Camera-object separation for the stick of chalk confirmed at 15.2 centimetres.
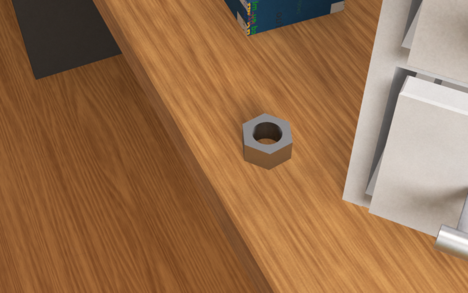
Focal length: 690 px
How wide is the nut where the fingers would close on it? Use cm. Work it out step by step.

Depth ~ 36.5 cm
Opposite edges: (242, 144), (292, 139)
Size in the image = sqrt((292 - 242)**2 + (144 - 139)**2) = 50 px
Actual size = depth * size in the image / focal length = 36.5 * 50 / 690 = 2.6 cm
